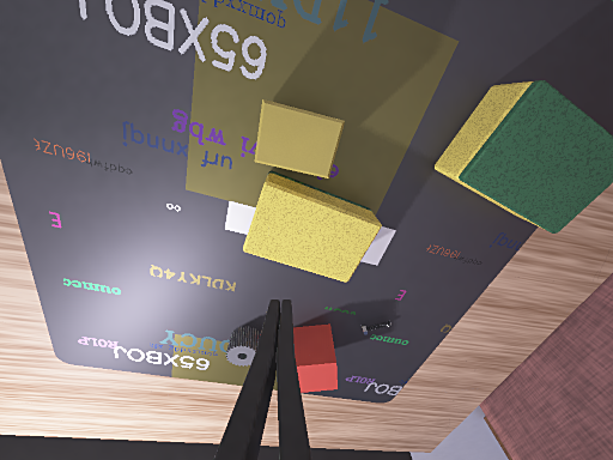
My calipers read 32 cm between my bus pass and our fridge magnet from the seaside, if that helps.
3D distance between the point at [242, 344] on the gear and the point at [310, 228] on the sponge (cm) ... 15
